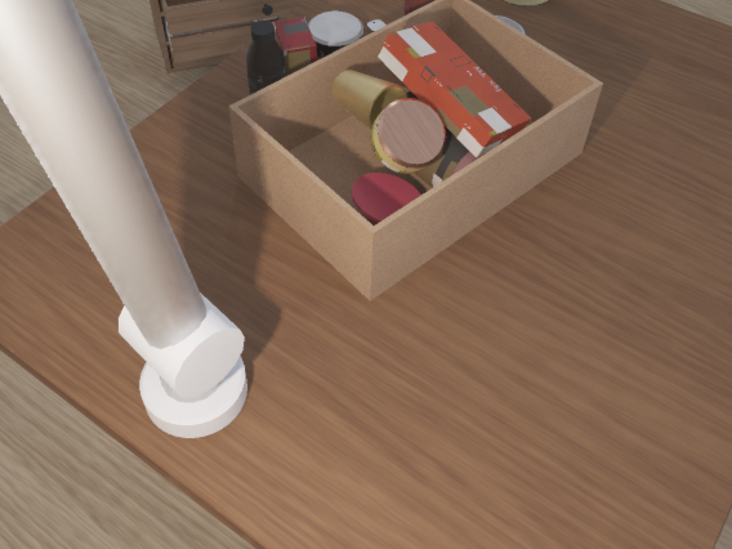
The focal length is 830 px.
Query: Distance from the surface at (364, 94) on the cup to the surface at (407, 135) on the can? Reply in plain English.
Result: Straight-line distance, the surface at (407, 135) on the can to the surface at (364, 94) on the cup: 8.1cm.
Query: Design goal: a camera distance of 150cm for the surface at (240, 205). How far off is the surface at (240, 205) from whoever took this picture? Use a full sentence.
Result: The distance from the camera to the surface at (240, 205) is 103.8cm.
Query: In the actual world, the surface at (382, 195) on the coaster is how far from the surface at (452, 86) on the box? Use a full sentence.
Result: A straight line from the surface at (382, 195) on the coaster to the surface at (452, 86) on the box would be 15.4cm long.
